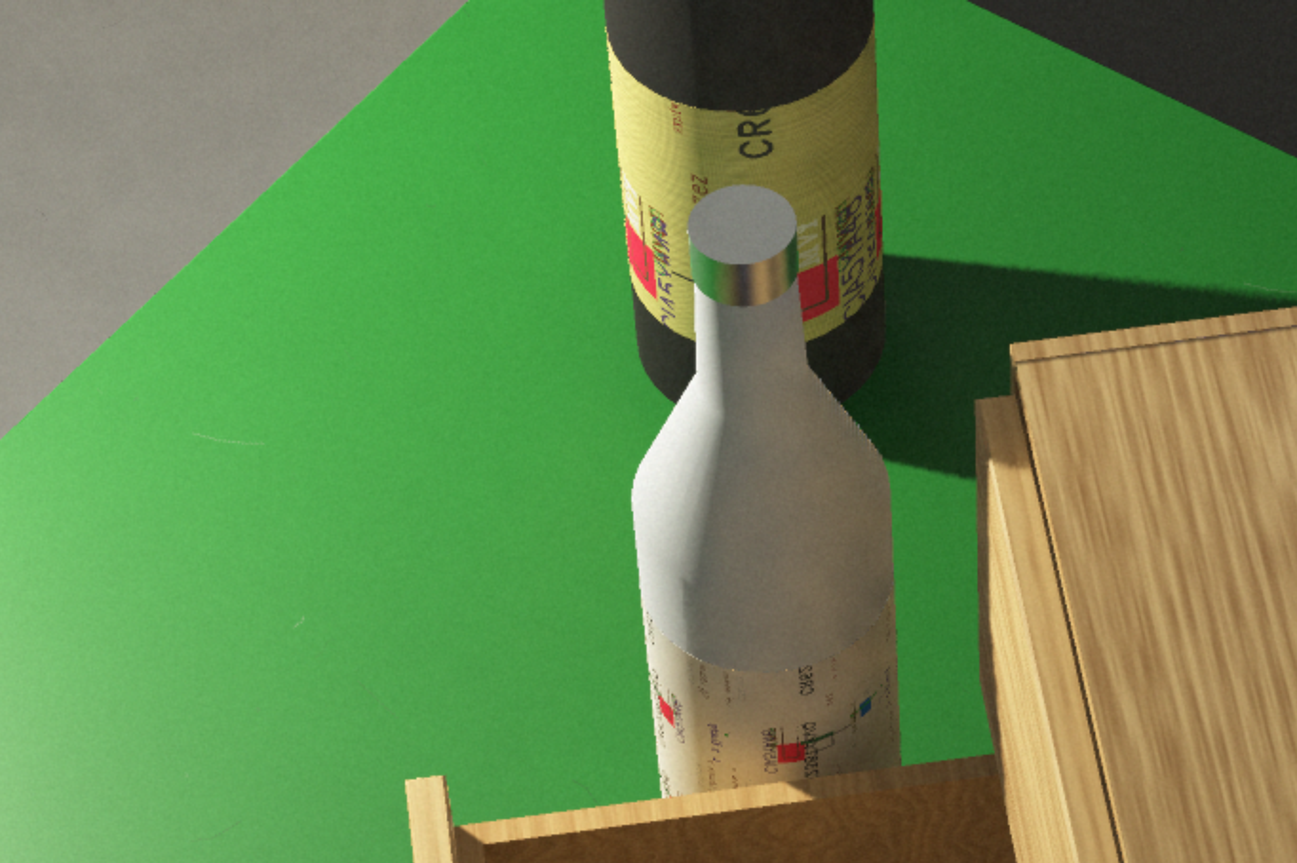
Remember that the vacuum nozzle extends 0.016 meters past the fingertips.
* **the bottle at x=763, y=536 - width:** 0.07 meters
